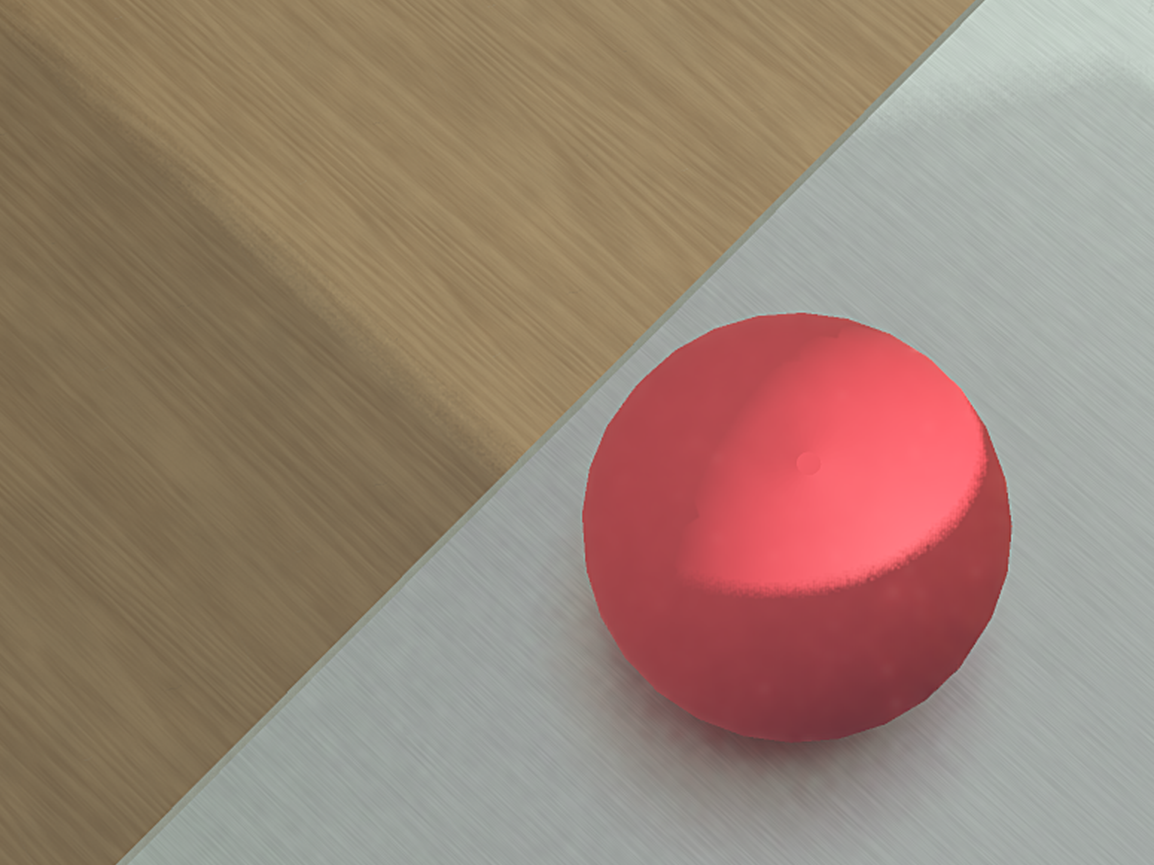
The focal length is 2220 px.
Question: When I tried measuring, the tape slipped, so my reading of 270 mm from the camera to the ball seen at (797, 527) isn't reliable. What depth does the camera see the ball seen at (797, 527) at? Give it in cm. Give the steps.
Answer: Real size ≈ 6.6 cm
Endpoints: (619, 409), (973, 644)
Size in pixels = √((973 - 619)² + (644 - 409)²) = 425 px
Distance from the camera = focal length · real size / size in pixels = 2220 · 6.6 / 425 = 34.5 cm
